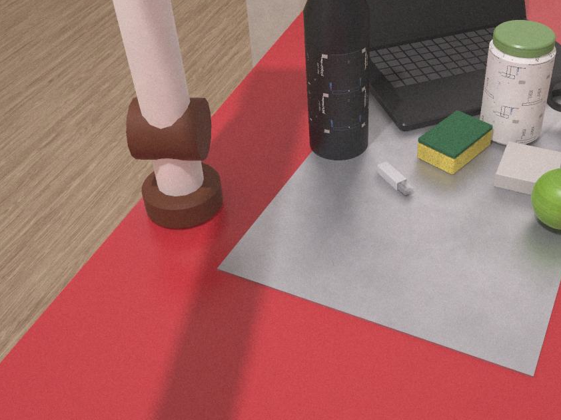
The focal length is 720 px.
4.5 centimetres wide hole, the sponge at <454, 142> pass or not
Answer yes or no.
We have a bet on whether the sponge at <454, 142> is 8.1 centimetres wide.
No
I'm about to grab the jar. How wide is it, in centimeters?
7.6 centimetres
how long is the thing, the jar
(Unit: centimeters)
15.1 centimetres
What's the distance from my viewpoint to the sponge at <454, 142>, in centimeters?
87.3 centimetres
